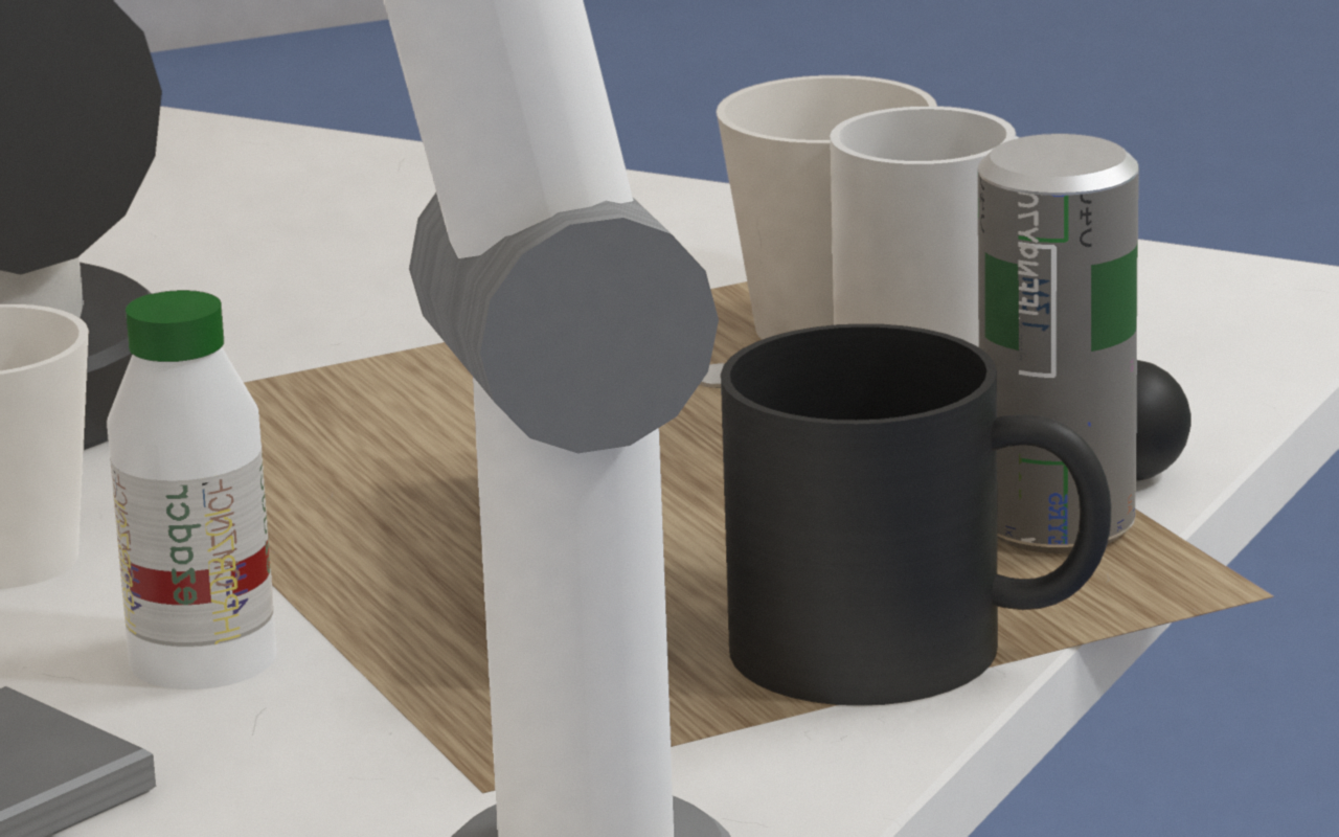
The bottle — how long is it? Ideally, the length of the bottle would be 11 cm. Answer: 13 cm
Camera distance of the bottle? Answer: 130 cm
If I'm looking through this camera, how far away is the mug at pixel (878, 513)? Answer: 127 cm
